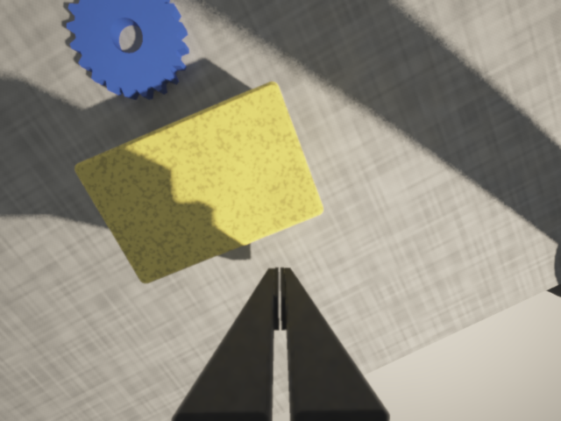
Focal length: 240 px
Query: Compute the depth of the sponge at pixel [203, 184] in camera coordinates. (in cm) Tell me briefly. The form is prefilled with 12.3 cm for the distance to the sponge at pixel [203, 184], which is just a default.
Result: I'd estimate 10.6 cm.
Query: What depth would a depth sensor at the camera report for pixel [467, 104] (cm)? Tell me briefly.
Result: The camera is 14.3 cm from pixel [467, 104].
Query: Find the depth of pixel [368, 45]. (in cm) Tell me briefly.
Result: 13.4 cm, roughly.
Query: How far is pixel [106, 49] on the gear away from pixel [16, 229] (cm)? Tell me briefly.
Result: It comes to 12.2 cm.
